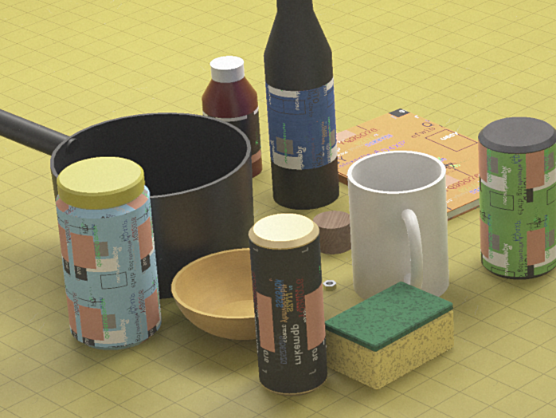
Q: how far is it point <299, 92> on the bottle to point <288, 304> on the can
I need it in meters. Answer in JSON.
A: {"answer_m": 0.32}
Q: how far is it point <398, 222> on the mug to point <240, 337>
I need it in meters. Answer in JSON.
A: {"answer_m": 0.16}
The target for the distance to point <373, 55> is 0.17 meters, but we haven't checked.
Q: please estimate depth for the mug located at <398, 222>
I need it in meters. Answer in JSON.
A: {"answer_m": 1.85}
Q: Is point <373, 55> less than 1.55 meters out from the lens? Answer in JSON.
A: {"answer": false}
